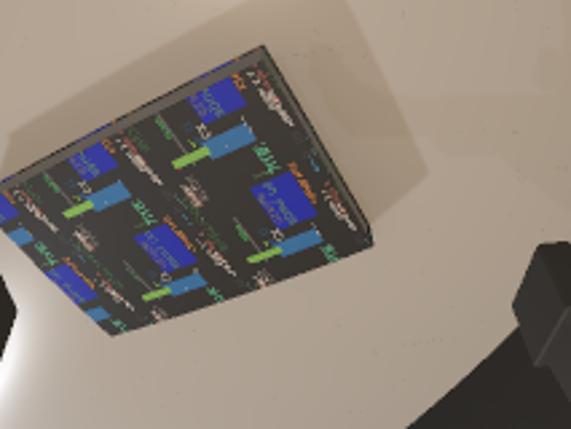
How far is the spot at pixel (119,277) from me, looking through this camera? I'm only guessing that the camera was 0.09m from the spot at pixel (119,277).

0.4m

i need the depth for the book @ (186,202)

0.35m

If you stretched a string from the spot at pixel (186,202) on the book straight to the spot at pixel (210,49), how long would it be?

0.1m

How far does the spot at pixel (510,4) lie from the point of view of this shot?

0.29m

